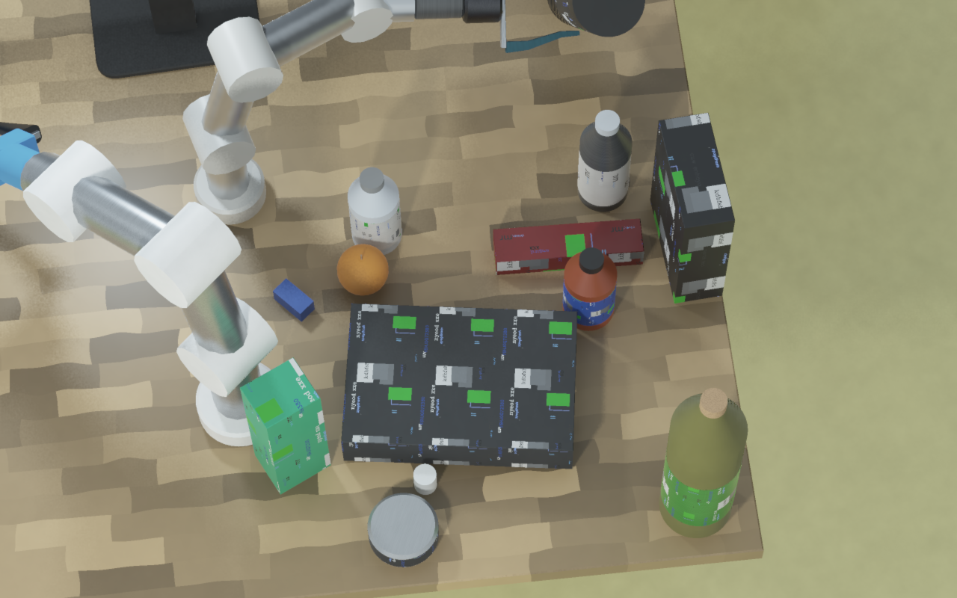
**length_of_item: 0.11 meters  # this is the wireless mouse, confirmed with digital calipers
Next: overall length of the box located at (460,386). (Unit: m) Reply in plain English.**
around 0.28 meters

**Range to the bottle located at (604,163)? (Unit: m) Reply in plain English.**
3.21 meters from the camera.

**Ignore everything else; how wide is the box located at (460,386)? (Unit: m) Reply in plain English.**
Approximately 0.19 meters.

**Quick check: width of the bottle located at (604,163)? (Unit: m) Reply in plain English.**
Approximately 0.06 meters.

